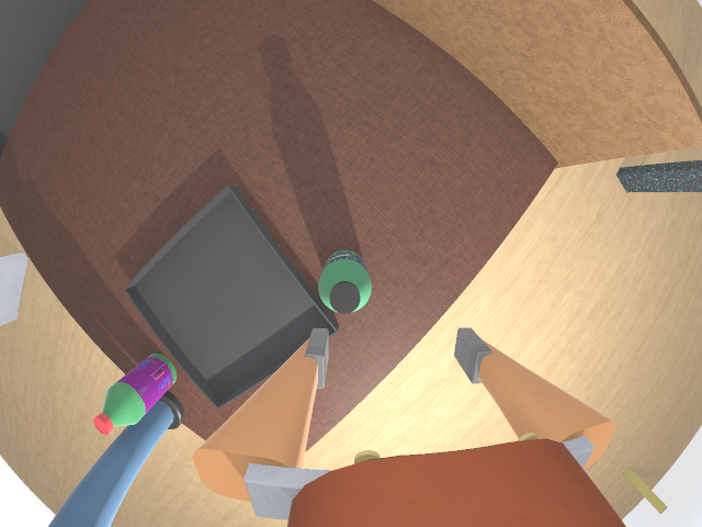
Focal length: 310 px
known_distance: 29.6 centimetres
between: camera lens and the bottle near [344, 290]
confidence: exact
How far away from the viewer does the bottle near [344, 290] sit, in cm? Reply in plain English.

Relative to the camera, the bottle near [344, 290] sits at a depth of 29.6 centimetres.

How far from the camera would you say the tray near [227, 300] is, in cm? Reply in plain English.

The tray near [227, 300] has a depth from the camera of 45 centimetres.

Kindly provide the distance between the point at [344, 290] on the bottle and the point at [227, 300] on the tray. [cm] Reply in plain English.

As the crow flies, the point at [344, 290] on the bottle to the point at [227, 300] on the tray is 24.3 centimetres.

